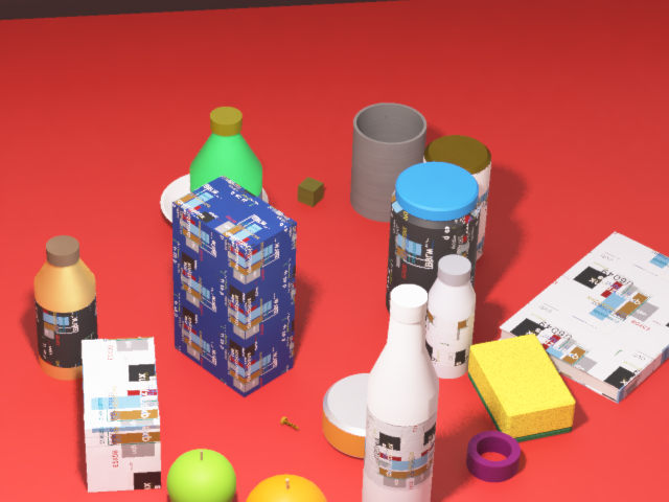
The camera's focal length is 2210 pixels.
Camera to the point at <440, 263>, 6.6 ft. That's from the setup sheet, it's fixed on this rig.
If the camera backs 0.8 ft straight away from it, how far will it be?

7.4 ft

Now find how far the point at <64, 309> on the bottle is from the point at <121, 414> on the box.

about 0.5 ft

